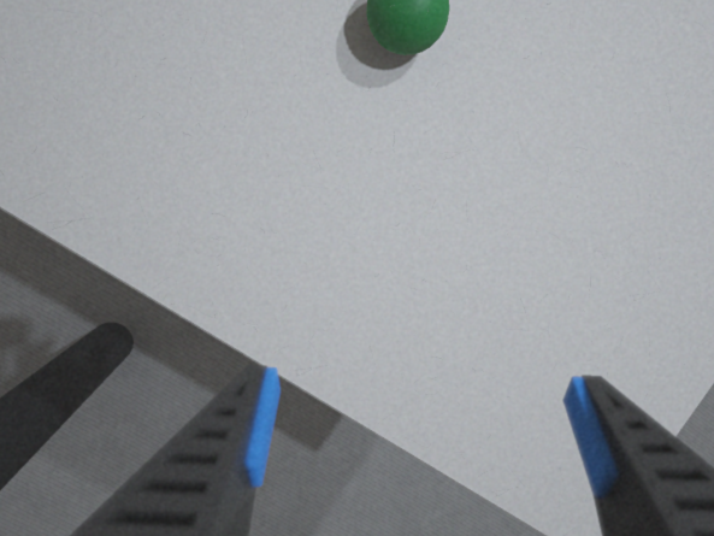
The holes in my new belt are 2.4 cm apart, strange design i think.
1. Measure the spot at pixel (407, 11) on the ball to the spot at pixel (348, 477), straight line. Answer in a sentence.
My estimate is 115.3 cm.
